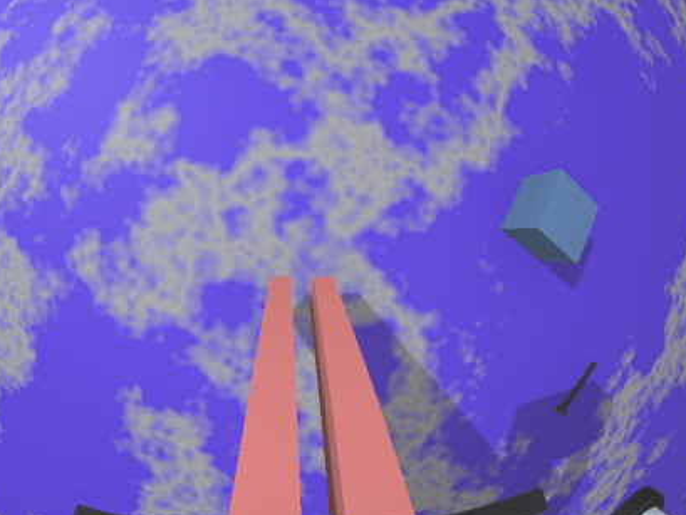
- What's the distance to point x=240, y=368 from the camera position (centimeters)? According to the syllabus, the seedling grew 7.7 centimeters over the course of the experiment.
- ~14.2 centimeters
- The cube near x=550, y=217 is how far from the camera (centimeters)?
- ~12.8 centimeters
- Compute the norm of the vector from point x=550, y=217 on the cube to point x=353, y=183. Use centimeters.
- ~8.2 centimeters
